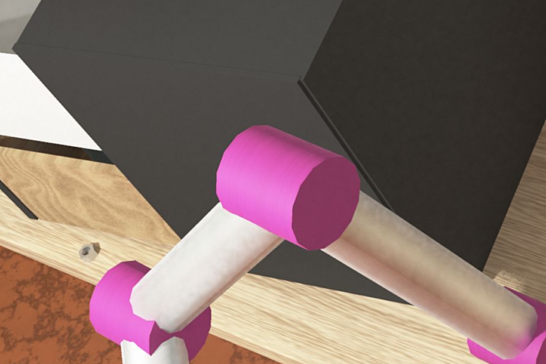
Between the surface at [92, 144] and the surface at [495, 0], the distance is 0.4 metres.
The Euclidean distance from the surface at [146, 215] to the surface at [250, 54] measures 0.4 metres.
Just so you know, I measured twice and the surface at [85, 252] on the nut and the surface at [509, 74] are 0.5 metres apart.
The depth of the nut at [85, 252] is 1.8 metres.
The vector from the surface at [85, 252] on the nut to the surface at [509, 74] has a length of 0.5 metres.
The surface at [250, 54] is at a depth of 1.3 metres.
